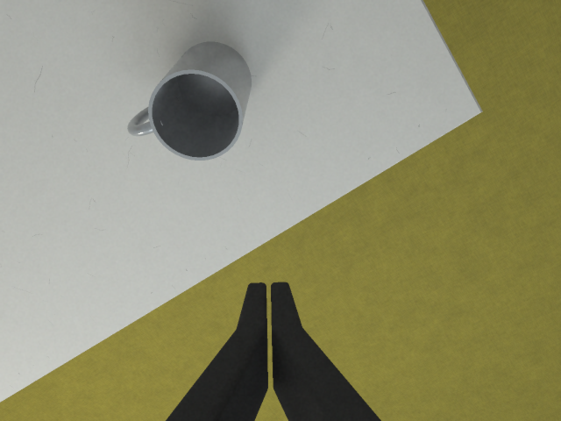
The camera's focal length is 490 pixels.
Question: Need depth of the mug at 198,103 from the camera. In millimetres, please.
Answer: 489 millimeters.

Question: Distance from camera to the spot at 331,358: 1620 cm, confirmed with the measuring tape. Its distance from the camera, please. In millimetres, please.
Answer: That 1620 cm doesn't fit this picture. I'd estimate 1620 millimeters.

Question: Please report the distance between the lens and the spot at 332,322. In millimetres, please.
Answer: 1540 millimeters.

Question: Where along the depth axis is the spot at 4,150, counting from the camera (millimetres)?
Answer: 522 millimeters.

